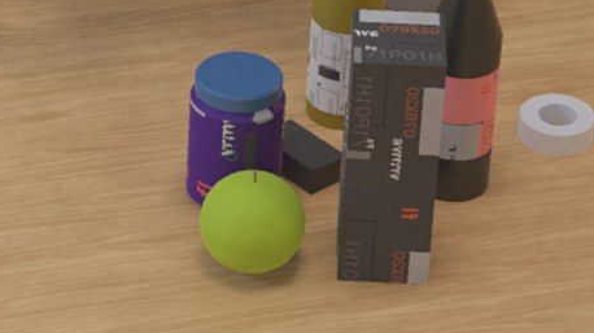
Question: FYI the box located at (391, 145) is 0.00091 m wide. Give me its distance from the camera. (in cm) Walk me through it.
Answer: 0.00091 m can't be right, so I'll go by the picture.
Physical size ≈ 7.2 cm
Edge pixels: (342, 143), (439, 150)
Size in pixels = √((439 − 342)² + (150 − 143)²) = 97 px
Focal length ≈ 3890 px
Distance from the camera = focal length × physical size / size in pixels = 3890 × 7.2 / 97 = 288.7 cm
